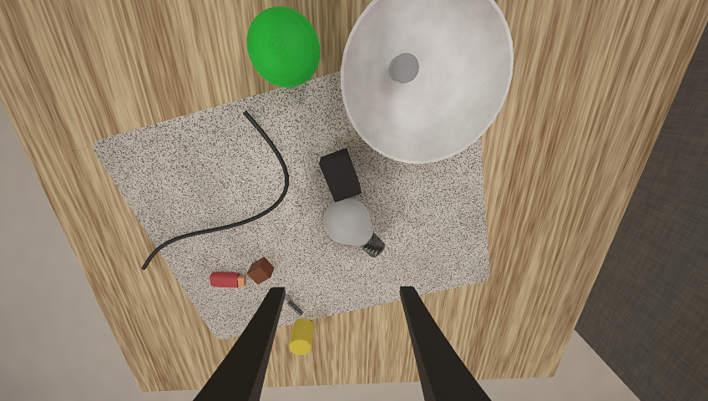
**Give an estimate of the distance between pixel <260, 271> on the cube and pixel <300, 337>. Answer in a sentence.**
My estimate is 12.1 centimeters.

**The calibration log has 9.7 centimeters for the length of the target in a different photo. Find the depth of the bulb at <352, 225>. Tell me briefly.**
31.1 centimeters, roughly.

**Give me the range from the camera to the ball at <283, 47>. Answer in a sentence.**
The ball at <283, 47> sits about 22.9 centimeters away.

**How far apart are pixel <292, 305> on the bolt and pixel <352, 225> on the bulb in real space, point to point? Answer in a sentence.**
It comes to 18.9 centimeters.

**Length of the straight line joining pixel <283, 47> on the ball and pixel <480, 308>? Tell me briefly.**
Close to 45.5 centimeters.

